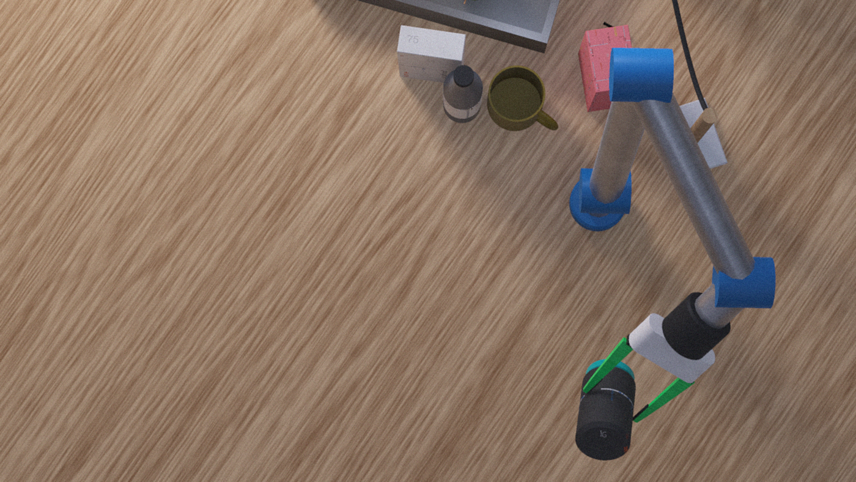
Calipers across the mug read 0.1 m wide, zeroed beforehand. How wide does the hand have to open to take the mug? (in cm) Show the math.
Actual span ≈ 10.0 cm, as given
No estimate is needed, so the answer is 10.0 cm.
